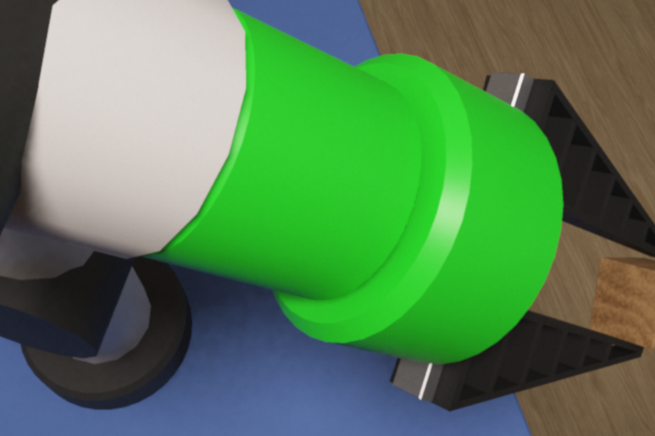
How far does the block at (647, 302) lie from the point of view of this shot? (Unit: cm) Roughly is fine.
approximately 33 centimetres
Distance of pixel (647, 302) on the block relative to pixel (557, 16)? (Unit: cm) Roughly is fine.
approximately 138 centimetres
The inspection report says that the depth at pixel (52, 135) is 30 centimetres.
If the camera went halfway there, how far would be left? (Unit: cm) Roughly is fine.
15 centimetres
